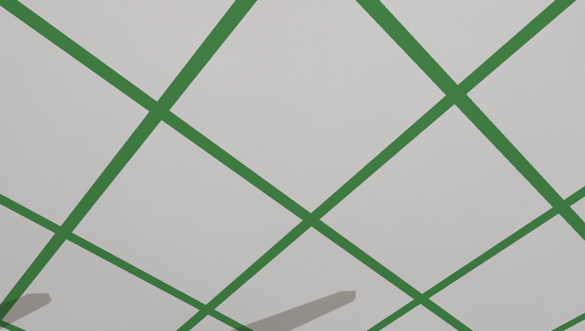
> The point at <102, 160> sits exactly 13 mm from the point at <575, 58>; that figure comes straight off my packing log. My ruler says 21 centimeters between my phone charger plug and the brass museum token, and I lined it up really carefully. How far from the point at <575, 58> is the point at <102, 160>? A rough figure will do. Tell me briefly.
It looks closer to 13 centimeters, so I'd double-check that 13 mm.
